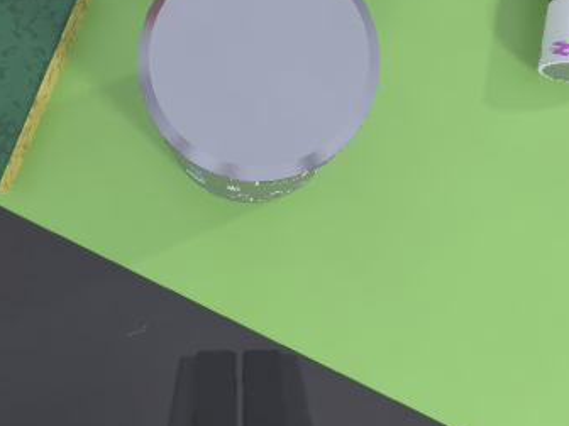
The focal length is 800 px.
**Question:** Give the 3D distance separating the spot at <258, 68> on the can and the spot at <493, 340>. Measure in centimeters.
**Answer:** 17.8 cm

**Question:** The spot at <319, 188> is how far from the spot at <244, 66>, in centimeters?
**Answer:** 11.8 cm

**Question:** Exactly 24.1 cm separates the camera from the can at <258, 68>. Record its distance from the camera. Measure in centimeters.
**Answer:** 24.1 cm

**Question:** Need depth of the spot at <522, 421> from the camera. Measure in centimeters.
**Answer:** 35.1 cm

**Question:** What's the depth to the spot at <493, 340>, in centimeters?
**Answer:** 35.2 cm

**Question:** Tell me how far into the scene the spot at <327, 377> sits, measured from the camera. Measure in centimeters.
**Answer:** 34.9 cm

